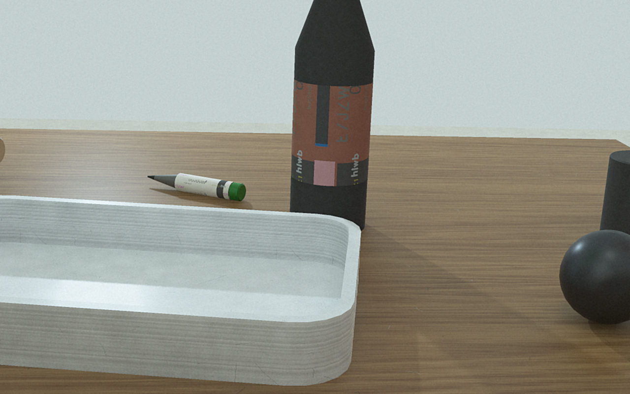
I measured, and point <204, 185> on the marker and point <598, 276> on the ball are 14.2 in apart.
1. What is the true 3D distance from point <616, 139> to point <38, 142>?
It comes to 189.4 in.
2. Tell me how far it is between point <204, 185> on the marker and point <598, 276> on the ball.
It's 14.2 in.
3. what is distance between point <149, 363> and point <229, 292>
4.4 in
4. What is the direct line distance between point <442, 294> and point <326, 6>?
8.8 in
